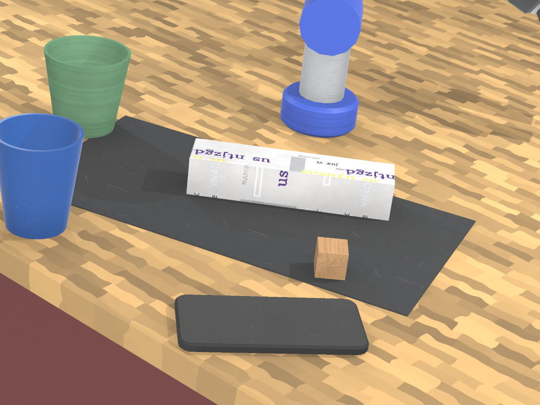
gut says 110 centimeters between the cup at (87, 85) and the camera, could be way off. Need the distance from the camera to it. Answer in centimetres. 129.1 centimeters, roughly.
